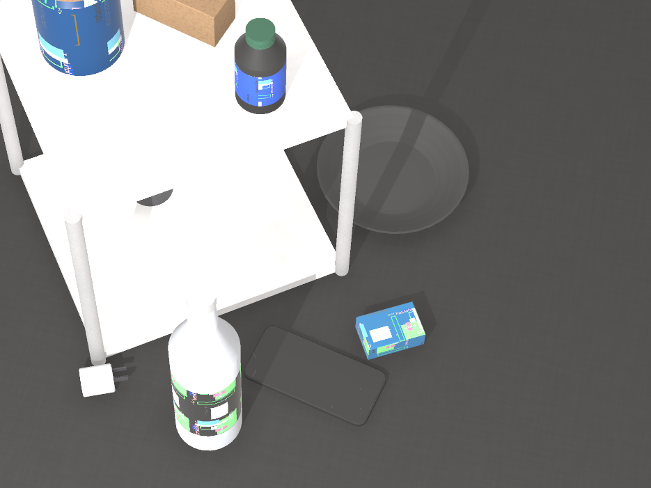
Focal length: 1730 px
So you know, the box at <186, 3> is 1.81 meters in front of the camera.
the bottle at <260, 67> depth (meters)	1.74
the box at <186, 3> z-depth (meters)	1.81
